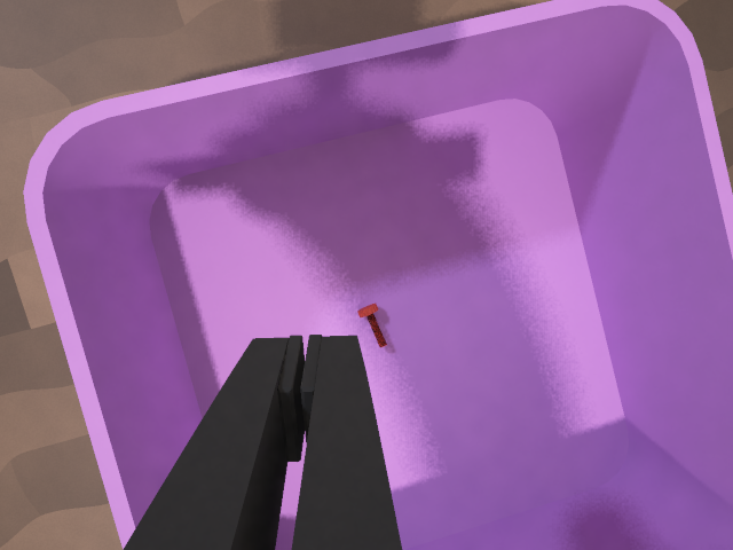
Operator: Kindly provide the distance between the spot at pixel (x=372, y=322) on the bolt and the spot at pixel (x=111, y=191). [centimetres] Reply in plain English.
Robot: Straight-line distance, the spot at pixel (x=372, y=322) on the bolt to the spot at pixel (x=111, y=191): 12 centimetres.
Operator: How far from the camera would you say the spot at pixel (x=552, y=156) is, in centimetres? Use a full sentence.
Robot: The z-distance from the camera to the spot at pixel (x=552, y=156) is 23.9 centimetres.
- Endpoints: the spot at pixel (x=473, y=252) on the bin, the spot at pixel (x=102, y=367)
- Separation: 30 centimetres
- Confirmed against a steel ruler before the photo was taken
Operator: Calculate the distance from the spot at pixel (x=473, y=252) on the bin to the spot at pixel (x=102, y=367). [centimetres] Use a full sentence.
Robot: Measured point to point, the spot at pixel (x=473, y=252) on the bin and the spot at pixel (x=102, y=367) are 30 centimetres apart.
